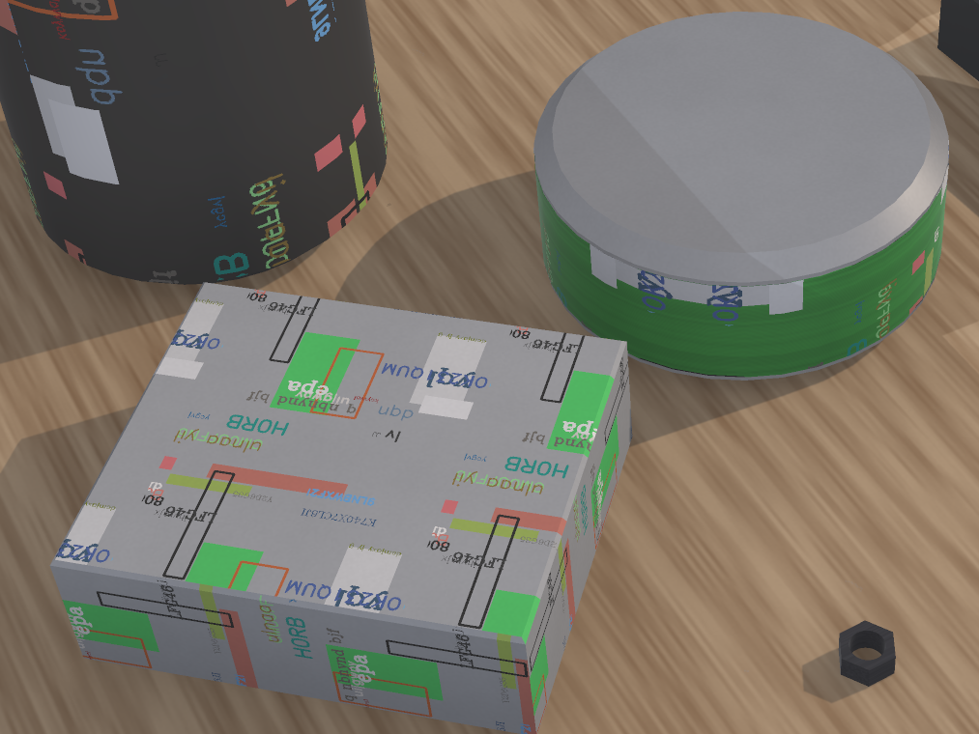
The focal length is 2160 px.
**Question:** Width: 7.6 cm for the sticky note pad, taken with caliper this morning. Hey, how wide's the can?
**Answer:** 8.1 cm.

